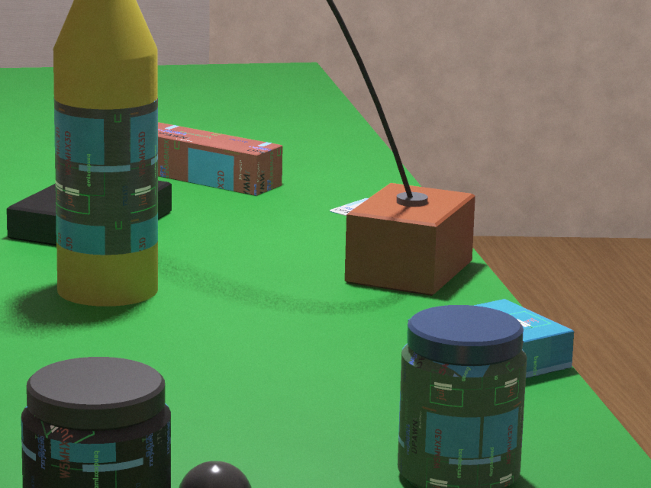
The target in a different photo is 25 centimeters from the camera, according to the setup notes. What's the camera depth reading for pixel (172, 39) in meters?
4.321 metres
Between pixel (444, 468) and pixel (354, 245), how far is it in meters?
0.395 metres
